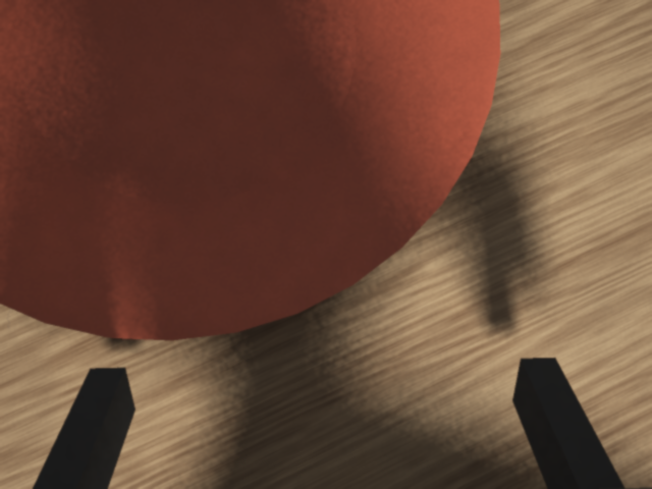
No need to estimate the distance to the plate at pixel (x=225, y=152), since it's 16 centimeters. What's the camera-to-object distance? According to the information above, 16 centimeters.
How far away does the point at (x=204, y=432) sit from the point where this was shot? The camera is 14.8 centimeters from the point at (x=204, y=432).
